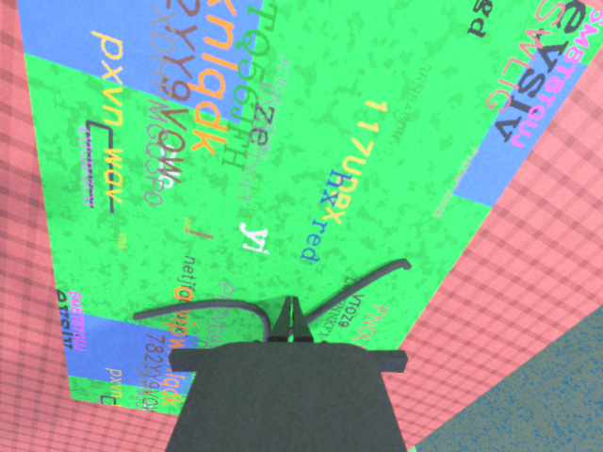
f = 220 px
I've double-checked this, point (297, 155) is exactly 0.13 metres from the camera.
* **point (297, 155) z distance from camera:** 0.13 metres.
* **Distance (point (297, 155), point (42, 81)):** 0.13 metres.
